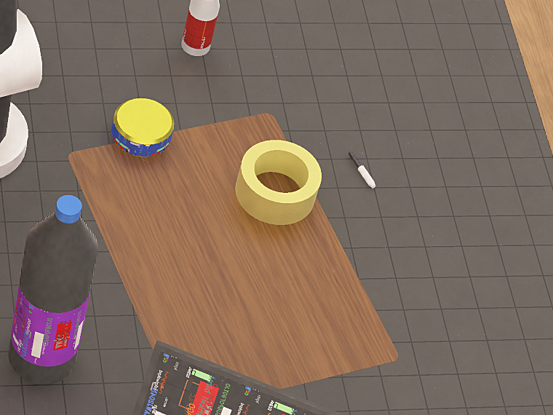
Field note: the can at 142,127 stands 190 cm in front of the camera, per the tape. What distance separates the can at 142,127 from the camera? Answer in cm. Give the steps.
Depth ≈ 190.0 cm, as given
So the depth is 190.0 cm.
